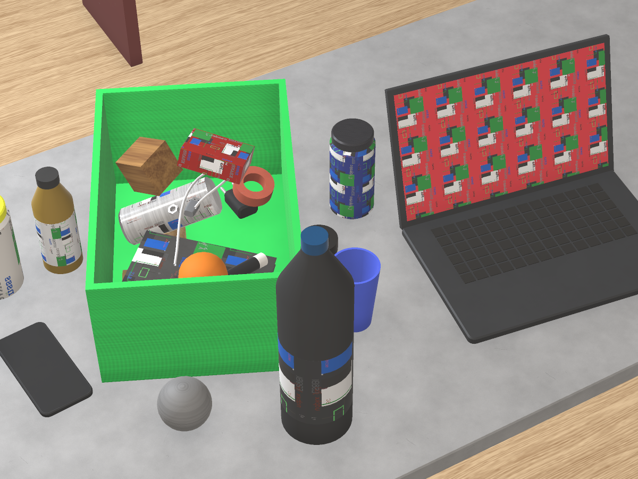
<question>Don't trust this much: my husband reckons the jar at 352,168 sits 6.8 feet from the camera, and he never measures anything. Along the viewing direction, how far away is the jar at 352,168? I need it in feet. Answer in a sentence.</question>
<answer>Seen from the camera, the jar at 352,168 lies at a depth of 6.2 feet.</answer>
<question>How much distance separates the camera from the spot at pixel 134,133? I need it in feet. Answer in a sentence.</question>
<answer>Along the camera's viewing axis, the spot at pixel 134,133 is 6.4 feet out.</answer>
